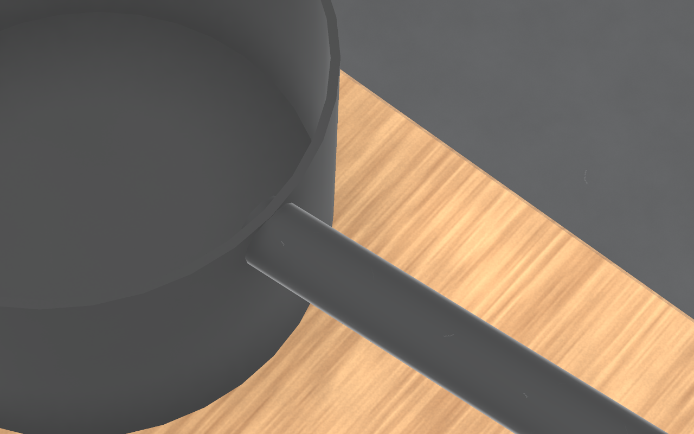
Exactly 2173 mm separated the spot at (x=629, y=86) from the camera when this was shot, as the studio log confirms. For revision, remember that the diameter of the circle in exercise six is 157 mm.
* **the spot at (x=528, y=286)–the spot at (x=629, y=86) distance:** 1181 mm
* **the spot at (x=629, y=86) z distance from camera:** 2173 mm
